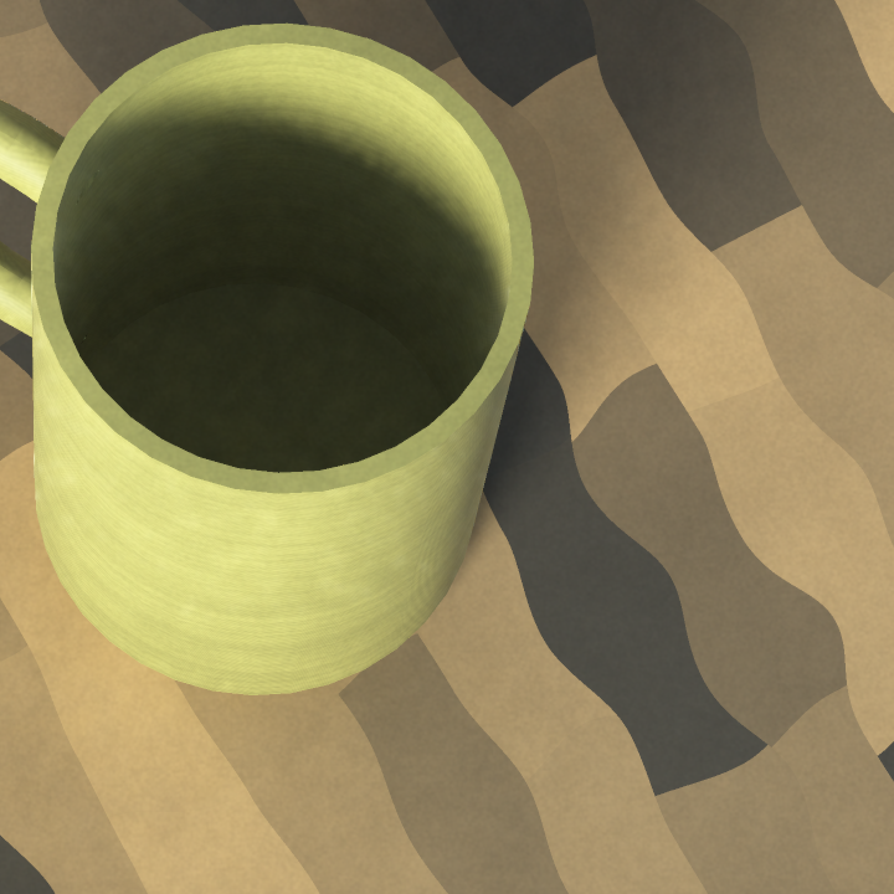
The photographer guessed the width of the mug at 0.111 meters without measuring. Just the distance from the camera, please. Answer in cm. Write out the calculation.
Actual span ≈ 8.1 cm
Edge pixels: (33, 420), (519, 180)
Apparent span = sqrt((519 - 33)^2 + (420 - 180)^2) = 542 px
Focal length ≈ 5060 px
Distance = focal length * actual span / apparent span = 5060 * 8.1 / 542 = 75.6 cm
